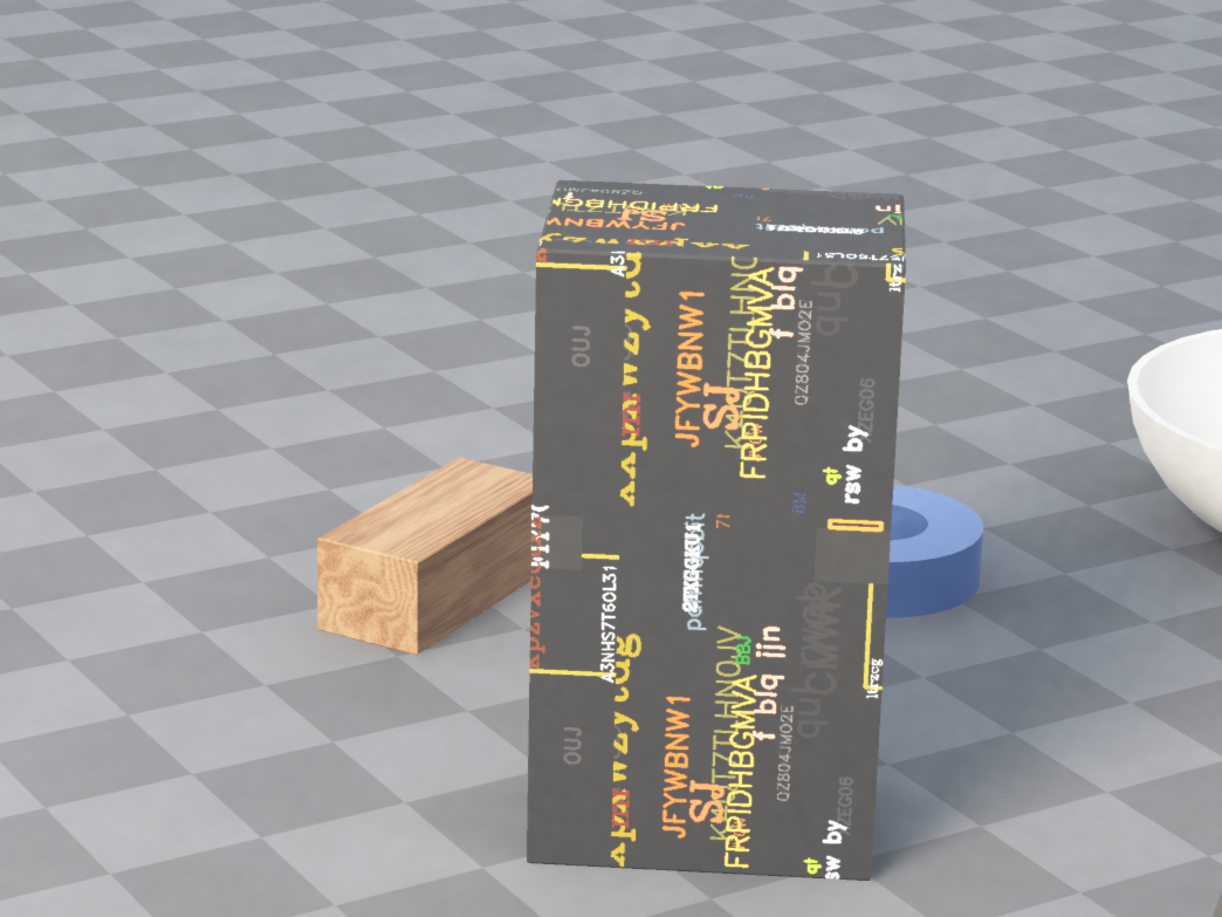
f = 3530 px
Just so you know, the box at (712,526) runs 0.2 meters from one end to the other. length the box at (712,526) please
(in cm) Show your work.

True span = 20.0 cm (your figure)
So the length is 20.0 cm.
